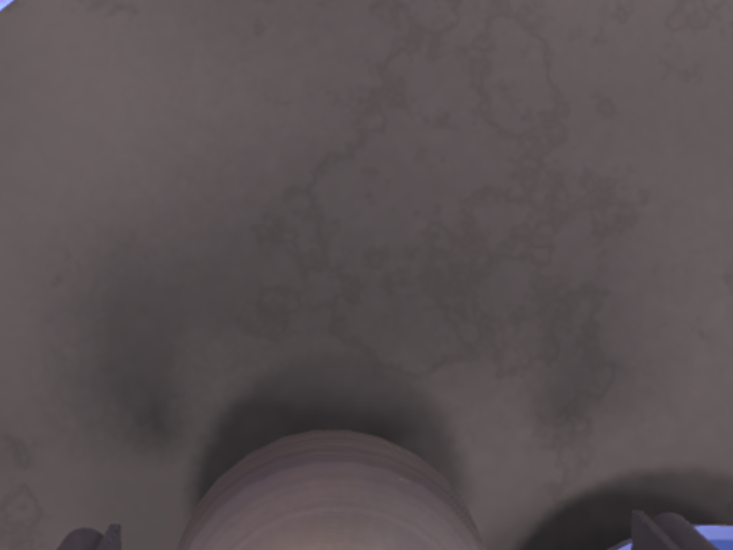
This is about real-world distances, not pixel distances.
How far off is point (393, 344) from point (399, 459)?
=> 0.041 meters
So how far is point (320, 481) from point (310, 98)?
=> 0.089 meters
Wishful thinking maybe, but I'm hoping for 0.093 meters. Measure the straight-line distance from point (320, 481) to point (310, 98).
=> 0.089 meters
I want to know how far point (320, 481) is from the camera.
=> 0.145 meters
